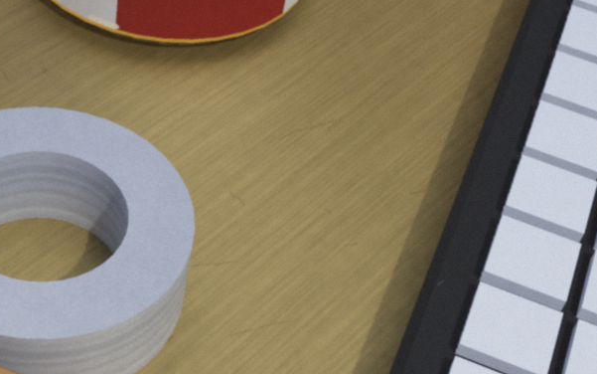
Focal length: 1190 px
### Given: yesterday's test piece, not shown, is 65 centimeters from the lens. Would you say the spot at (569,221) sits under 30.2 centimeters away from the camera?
Yes.

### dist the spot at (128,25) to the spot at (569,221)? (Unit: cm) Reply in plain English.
Looks like 10.8 centimeters.

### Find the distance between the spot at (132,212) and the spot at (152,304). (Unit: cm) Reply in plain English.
Close to 2.1 centimeters.

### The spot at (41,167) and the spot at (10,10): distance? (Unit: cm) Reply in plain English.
Just about 6.8 centimeters.

